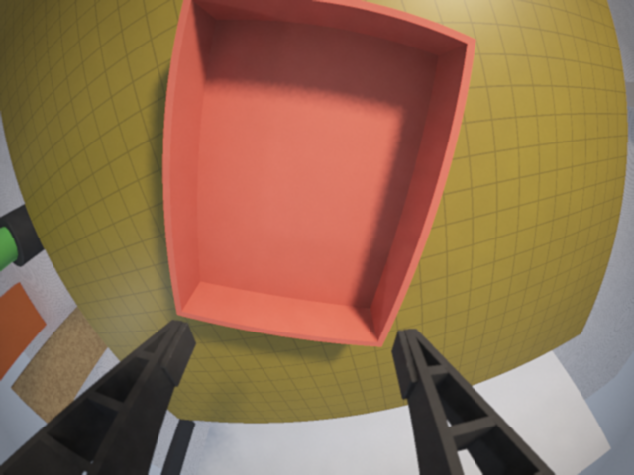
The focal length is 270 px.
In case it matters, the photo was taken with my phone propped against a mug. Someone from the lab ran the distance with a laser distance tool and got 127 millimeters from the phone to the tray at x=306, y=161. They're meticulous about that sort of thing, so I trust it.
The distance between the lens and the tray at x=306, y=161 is 127 millimeters.
